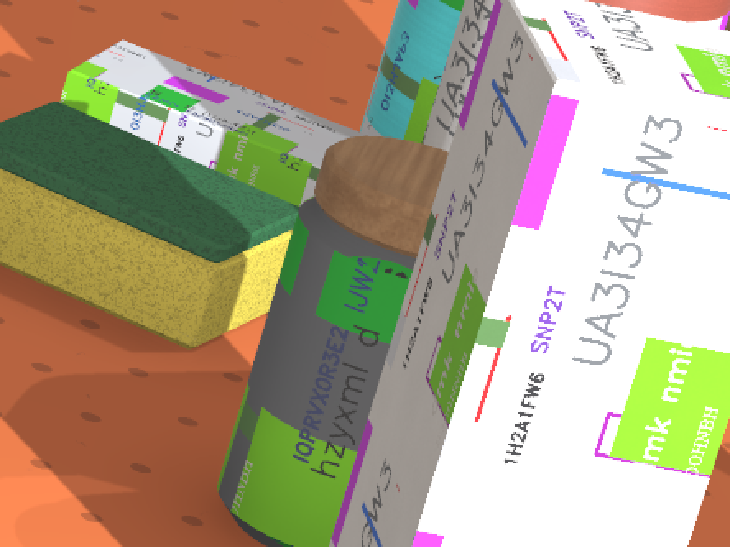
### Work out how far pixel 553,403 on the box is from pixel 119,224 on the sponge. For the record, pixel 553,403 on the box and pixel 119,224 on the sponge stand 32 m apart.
It looks closer to 32 centimeters, so I'd double-check that 32 m.

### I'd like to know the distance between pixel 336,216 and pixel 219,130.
24 centimeters

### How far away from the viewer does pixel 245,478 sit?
185 centimeters

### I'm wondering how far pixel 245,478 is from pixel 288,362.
4 centimeters

